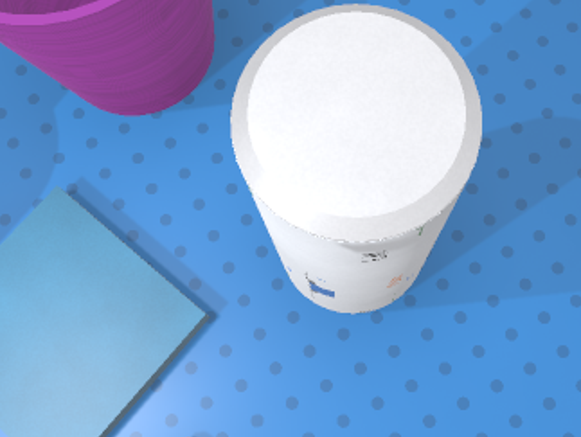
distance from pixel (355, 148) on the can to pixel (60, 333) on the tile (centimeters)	16.3
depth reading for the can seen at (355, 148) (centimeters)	16.1
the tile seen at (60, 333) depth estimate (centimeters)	28.3
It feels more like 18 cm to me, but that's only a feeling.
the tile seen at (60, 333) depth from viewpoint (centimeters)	28.3
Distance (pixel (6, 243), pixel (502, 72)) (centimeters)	19.5
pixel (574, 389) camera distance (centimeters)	27.5
